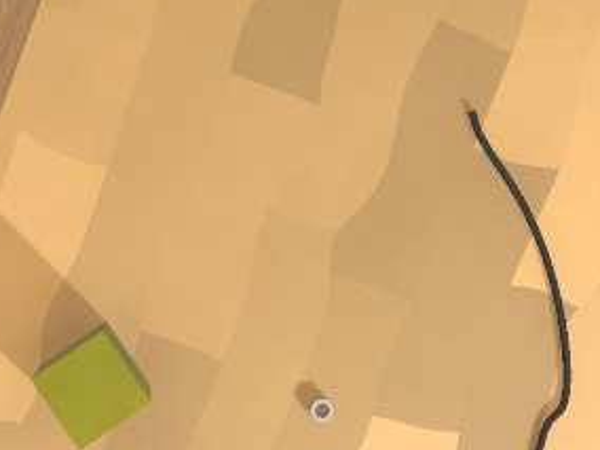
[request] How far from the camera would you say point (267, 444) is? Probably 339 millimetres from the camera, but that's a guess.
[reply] 364 millimetres
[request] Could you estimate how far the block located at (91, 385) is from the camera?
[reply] 316 millimetres
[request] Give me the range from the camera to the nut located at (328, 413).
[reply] 364 millimetres
